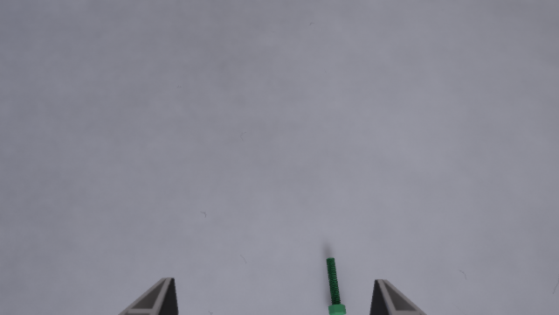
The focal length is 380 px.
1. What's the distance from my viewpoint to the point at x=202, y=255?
25.2 cm
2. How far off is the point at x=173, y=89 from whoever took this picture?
33 cm
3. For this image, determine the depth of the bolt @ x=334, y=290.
23.8 cm
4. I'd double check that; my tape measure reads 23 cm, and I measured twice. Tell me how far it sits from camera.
23 cm
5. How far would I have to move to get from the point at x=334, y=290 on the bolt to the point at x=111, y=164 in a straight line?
18 cm
